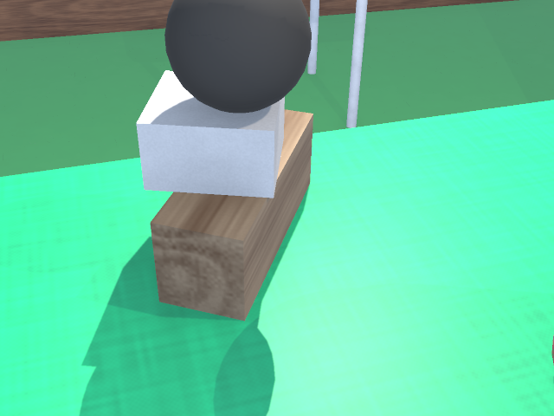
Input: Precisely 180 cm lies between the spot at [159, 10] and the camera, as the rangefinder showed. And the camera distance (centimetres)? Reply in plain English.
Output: It's 180 cm away.
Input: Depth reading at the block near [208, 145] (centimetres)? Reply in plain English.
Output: 14.6 cm.
